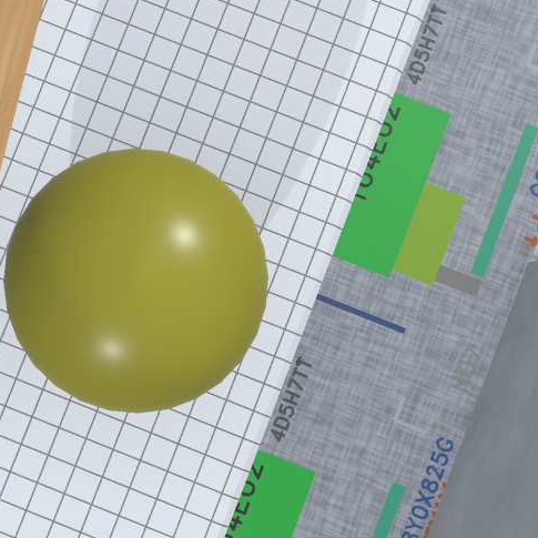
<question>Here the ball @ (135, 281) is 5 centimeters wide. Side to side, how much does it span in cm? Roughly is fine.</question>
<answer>5 centimeters</answer>
